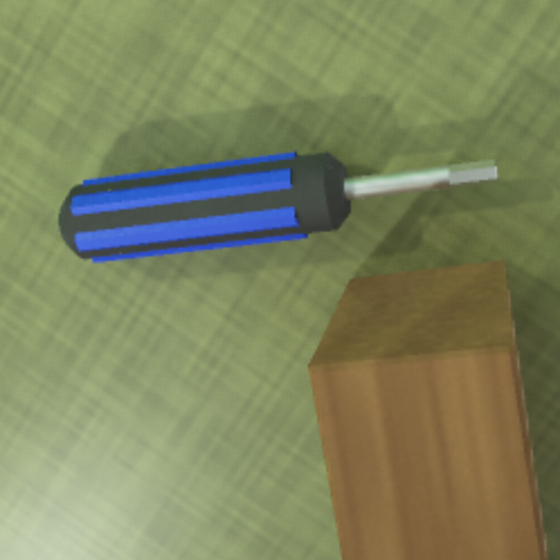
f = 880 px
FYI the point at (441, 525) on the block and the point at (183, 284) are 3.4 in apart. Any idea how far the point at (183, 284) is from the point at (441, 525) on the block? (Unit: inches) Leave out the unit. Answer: 3.4
